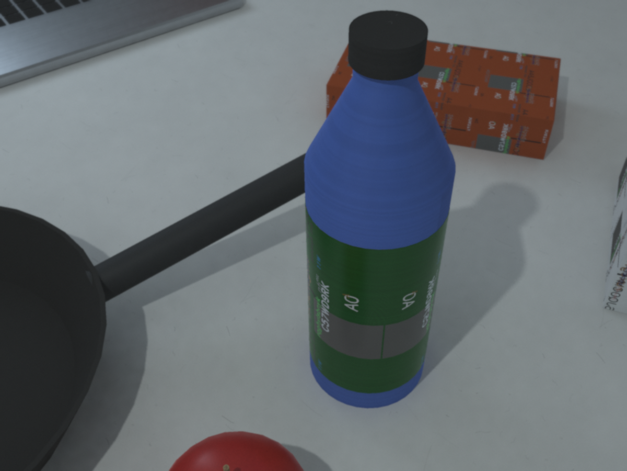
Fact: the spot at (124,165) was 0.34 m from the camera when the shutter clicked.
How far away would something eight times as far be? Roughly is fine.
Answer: It works out to 2.72 m.
